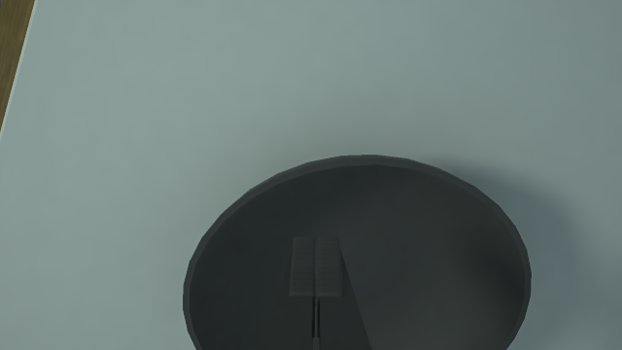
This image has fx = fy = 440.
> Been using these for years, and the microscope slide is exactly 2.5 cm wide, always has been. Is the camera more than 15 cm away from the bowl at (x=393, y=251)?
Yes.
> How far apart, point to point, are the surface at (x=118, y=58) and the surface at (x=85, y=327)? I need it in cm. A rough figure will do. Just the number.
17
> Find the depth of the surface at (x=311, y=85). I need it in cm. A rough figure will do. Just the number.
20
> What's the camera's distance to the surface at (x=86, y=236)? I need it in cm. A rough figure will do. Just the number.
23
